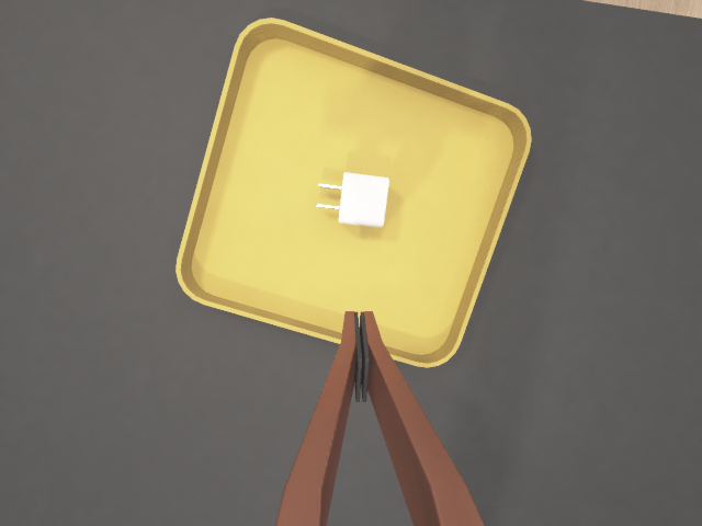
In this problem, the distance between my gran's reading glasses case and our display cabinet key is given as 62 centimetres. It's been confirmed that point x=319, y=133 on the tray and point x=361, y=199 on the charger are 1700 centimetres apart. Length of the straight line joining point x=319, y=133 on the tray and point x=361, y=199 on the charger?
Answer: 1700 centimetres can't be right. It looks like about 5.6 centimetres.
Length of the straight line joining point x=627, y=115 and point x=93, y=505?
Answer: about 47.7 centimetres
